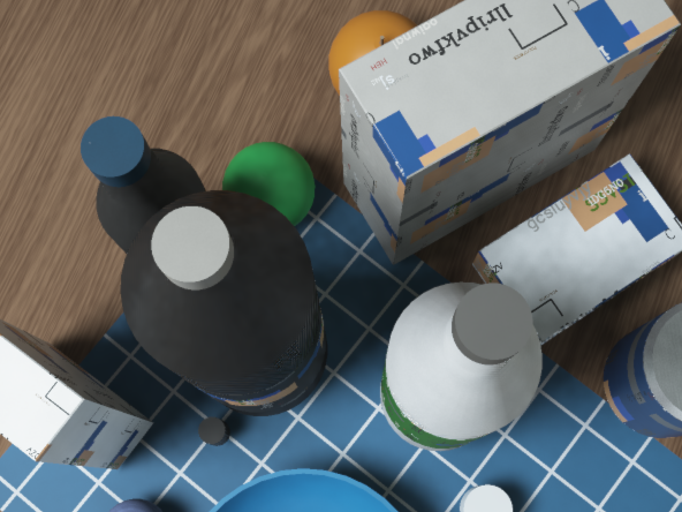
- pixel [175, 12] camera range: 0.769m
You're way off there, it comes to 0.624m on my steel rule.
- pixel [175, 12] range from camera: 0.624m
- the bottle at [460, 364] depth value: 0.367m
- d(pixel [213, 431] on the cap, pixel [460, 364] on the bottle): 0.217m
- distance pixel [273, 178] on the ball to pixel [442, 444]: 0.161m
